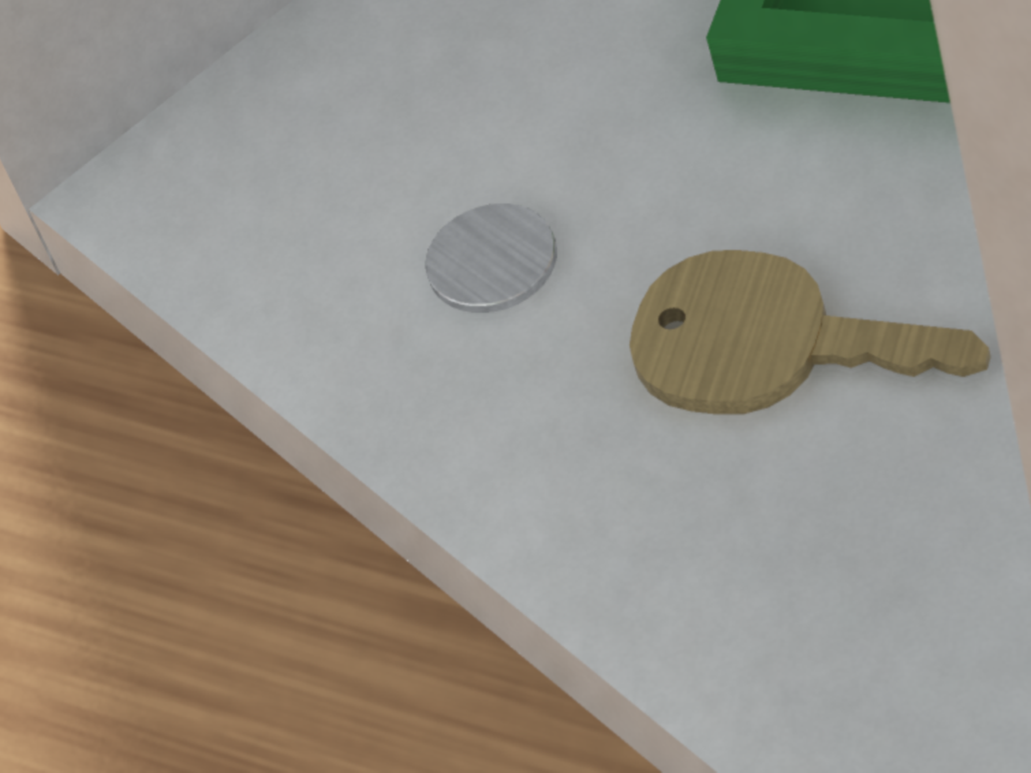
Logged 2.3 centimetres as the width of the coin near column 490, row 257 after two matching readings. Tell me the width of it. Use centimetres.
According to the information above, 2.3 centimetres.
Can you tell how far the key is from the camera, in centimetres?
Depth: 58.9 centimetres.
